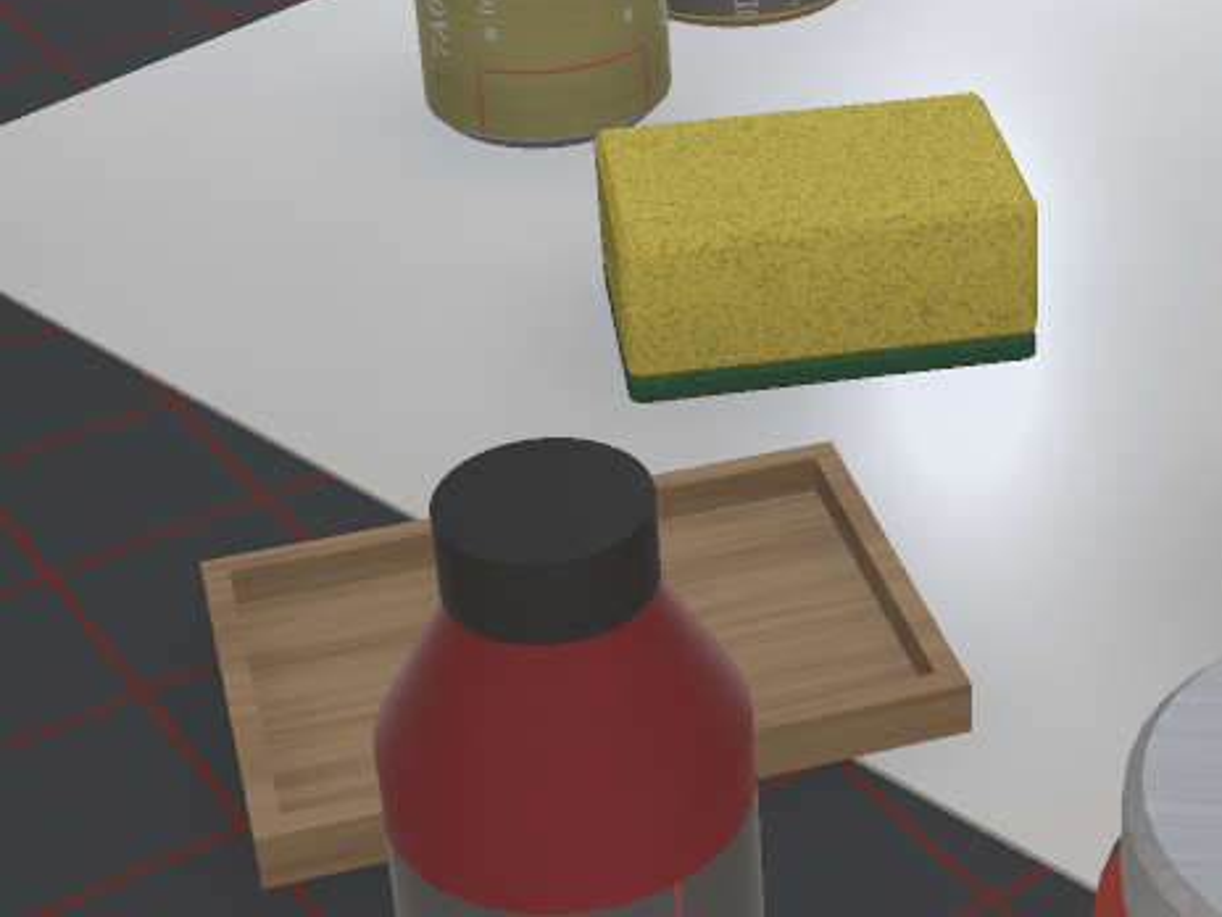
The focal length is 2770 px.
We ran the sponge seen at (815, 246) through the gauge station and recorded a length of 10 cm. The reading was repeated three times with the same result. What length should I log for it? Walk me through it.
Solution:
True size ≈ 10.0 cm (as stated)
No estimate is needed, so the answer is 10.0 cm.
